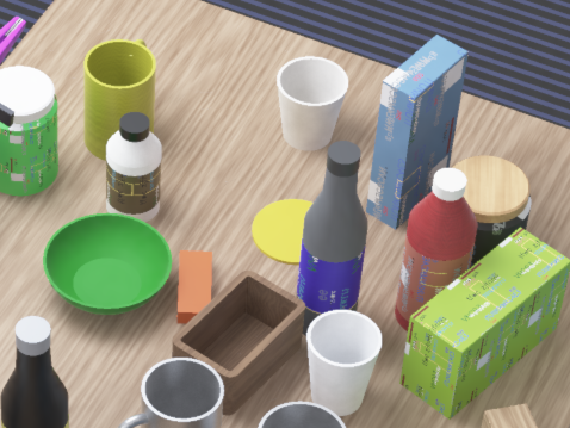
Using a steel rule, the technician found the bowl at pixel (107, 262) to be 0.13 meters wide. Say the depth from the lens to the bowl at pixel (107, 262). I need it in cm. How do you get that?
Physical span ≈ 13.0 cm (from the question)
Edge pixels: (43, 264), (171, 264)
Apparent span = 171 - 43 = 128 px
Focal length ≈ 2330 px
Distance from the camera = focal length × physical span / apparent span = 2330 × 13.0 / 128 = 236.6 cm
